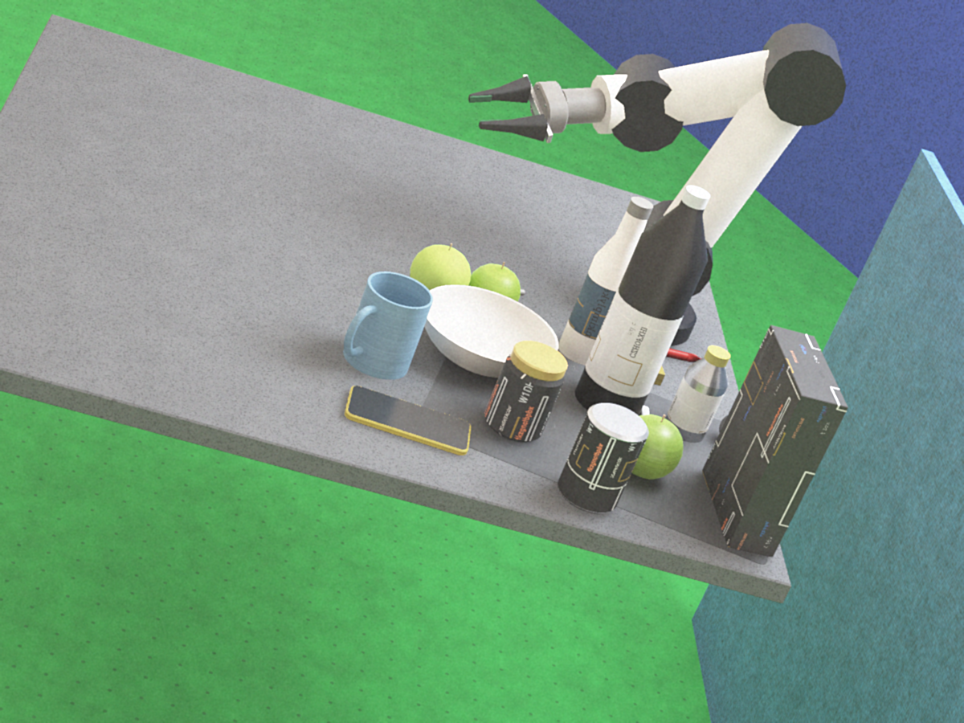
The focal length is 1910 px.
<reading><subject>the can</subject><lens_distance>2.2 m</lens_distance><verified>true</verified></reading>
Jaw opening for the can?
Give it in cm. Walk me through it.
Distance from the camera ≈ 220.0 cm (from the question)
Opposite edges: (574, 446), (631, 471)
Size in pixels = √((631 − 574)² + (471 − 446)²) = 62 px
Physical size = distance from the camera × size in pixels ÷ focal length = 220.0 × 62 ÷ 1910 = 7.1 cm
